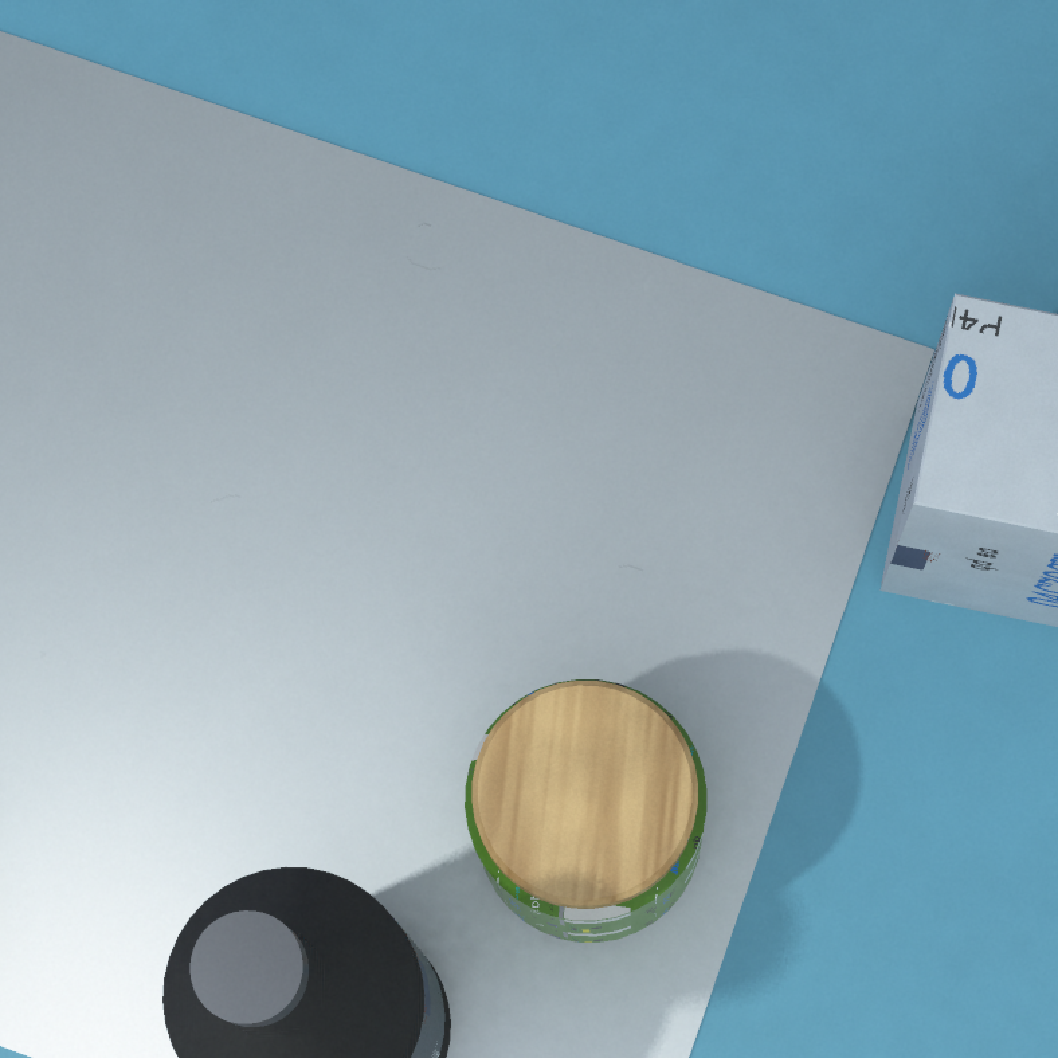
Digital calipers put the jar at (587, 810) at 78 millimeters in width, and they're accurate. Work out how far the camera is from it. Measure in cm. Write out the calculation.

Real span = 7.8 cm (as stated)
Opposite edges: (466, 810), (705, 810)
Span in the image = 705 - 466 = 239 px
Focal length ≈ 3430 px
Distance = focal length · real span / span in the image = 3430 · 7.8 / 239 = 111.9 cm
